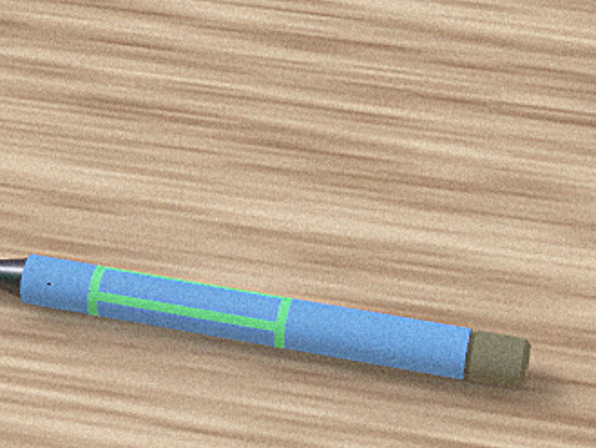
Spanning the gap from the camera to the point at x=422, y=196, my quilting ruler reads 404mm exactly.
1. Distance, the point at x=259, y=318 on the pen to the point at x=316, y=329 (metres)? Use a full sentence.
Taking depth into account, the point at x=259, y=318 on the pen and the point at x=316, y=329 are 0.01 metres apart.
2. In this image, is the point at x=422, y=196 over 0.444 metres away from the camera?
no
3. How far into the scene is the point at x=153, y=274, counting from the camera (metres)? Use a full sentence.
Measured from the camera, the point at x=153, y=274 is 0.381 metres away.
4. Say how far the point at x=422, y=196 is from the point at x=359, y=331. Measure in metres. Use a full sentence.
The 3D distance between the point at x=422, y=196 and the point at x=359, y=331 comes to 0.043 metres.
